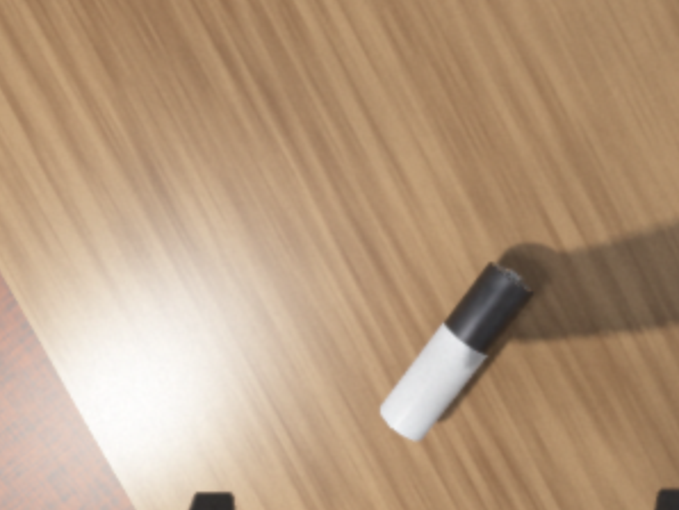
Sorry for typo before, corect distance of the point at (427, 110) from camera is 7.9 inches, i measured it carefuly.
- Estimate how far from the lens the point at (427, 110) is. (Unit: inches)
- 7.9 inches
